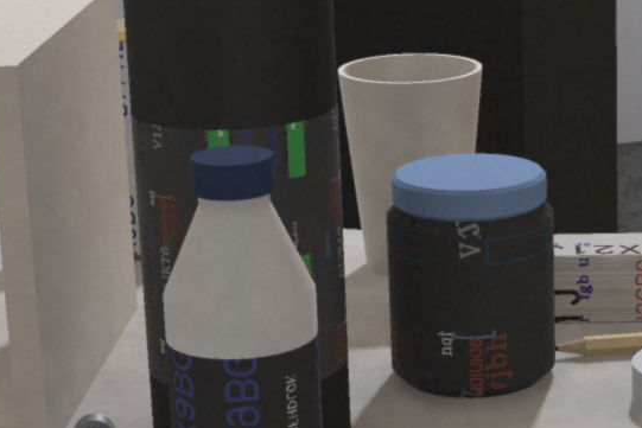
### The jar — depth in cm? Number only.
99.4

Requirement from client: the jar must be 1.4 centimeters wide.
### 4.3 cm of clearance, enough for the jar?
No

